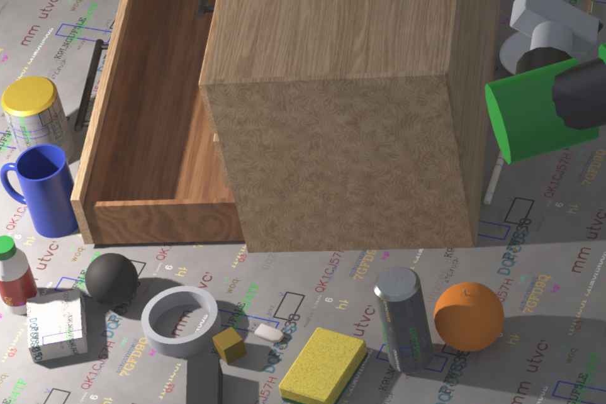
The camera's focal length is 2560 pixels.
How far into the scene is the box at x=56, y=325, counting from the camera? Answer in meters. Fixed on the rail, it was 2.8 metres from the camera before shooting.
According to the information above, 2.8 metres.
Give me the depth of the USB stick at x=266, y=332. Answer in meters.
The depth is 2.8 metres.
